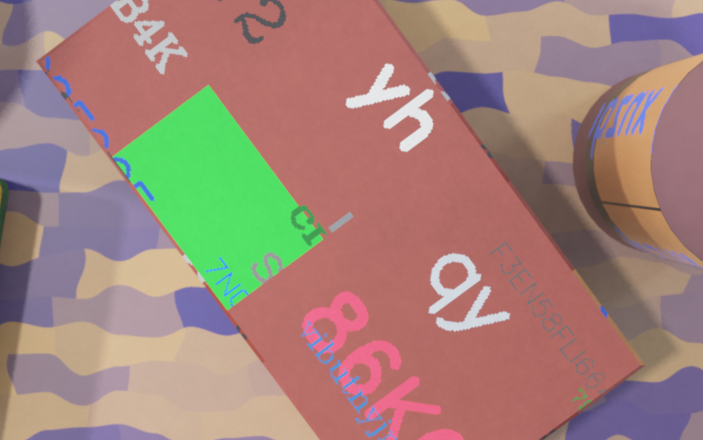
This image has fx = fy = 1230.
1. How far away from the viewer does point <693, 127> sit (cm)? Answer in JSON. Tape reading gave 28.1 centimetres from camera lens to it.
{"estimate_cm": 28.1}
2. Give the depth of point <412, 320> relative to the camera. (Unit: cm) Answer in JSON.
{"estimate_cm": 30.4}
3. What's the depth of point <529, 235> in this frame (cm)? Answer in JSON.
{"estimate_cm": 30.4}
